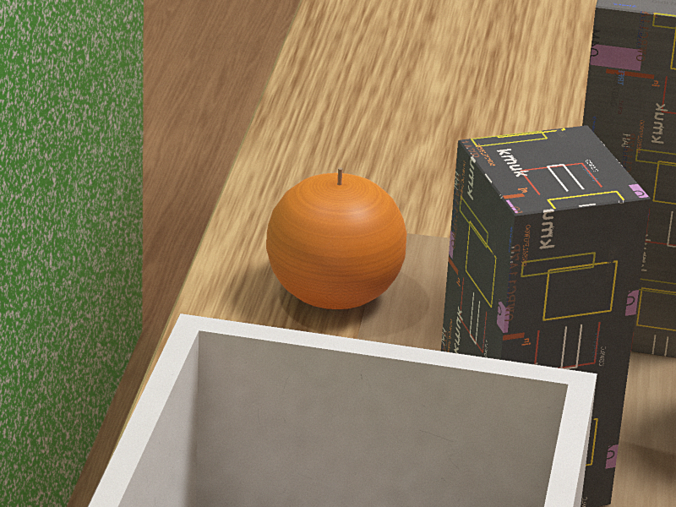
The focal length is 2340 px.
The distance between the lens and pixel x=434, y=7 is 171.8 centimetres.
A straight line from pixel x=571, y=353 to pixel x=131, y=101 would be 129 centimetres long.
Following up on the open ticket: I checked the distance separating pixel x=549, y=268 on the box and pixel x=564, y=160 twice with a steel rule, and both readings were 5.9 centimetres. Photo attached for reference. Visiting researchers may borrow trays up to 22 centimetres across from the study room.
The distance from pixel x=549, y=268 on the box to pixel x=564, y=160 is 5.9 centimetres.
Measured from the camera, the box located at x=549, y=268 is 111.3 centimetres away.
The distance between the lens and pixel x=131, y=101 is 237.5 centimetres.
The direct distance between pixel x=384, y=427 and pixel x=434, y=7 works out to 65.7 centimetres.
